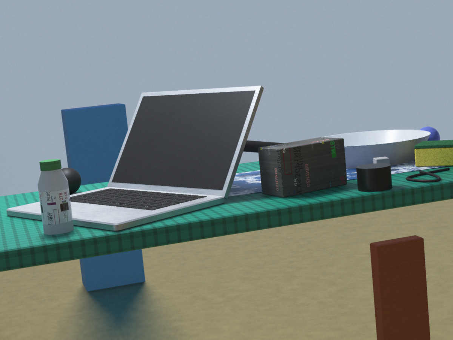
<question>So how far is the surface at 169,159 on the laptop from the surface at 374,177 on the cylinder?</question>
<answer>I get 0.37 m.</answer>
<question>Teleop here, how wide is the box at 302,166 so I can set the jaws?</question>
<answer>0.08 m, roughly.</answer>
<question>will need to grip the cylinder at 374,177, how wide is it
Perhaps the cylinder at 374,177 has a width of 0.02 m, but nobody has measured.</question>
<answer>Maybe 0.05 m.</answer>
